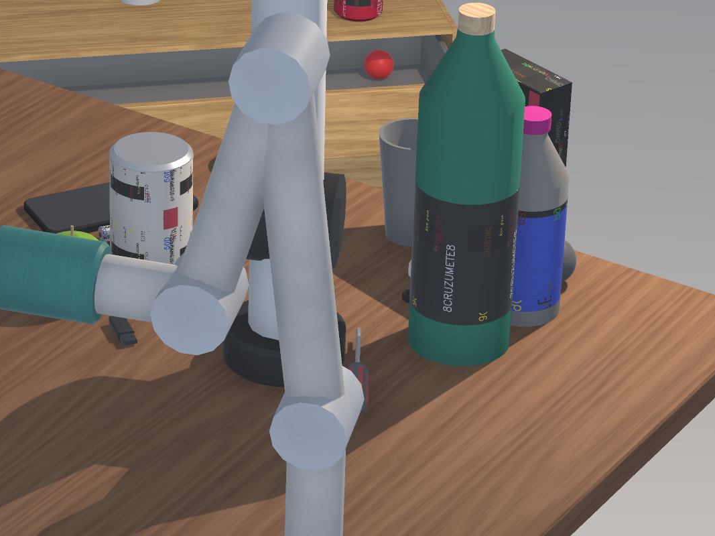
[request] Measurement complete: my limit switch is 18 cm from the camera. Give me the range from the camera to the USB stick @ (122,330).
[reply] 258 cm
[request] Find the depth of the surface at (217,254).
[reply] 205 cm
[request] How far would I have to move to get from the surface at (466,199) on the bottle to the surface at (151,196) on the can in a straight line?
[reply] 31 cm
